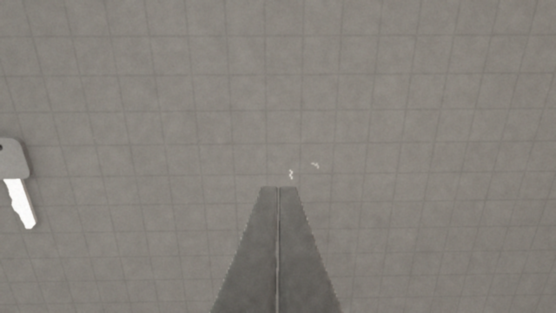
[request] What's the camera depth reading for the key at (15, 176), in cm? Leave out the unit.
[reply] 17.4
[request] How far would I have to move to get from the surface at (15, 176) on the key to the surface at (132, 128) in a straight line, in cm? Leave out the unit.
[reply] 6.7
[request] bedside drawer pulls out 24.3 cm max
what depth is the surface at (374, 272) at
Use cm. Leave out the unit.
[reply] 20.6
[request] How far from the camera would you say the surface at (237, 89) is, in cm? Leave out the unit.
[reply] 16.2
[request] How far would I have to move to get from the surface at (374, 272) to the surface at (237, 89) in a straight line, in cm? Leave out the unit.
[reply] 13.6
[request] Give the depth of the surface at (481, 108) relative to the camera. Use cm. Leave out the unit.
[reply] 16.9
